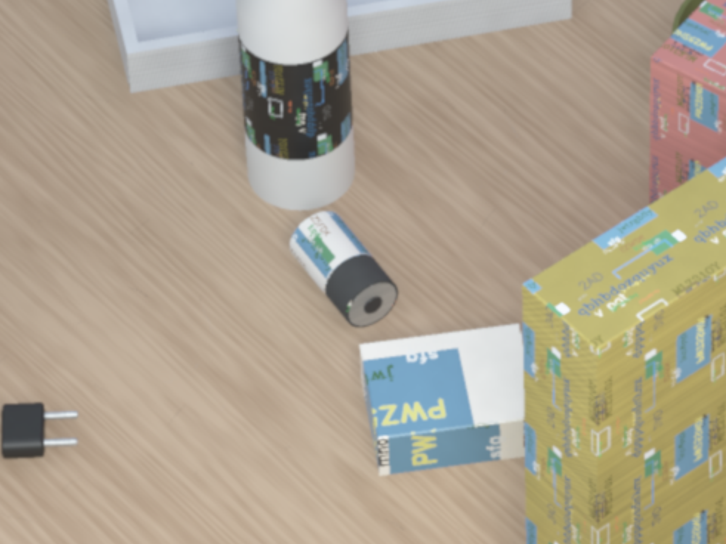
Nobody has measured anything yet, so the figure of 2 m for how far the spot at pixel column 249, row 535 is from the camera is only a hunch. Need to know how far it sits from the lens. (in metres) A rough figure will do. 2.8 m
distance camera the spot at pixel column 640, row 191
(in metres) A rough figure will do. 3 m
